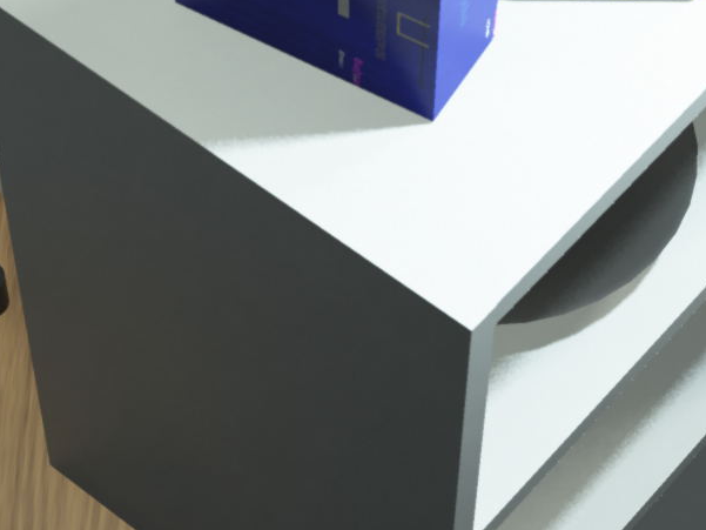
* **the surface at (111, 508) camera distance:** 1084 mm
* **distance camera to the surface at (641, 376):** 1115 mm
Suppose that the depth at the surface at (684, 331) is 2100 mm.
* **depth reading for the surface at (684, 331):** 2100 mm
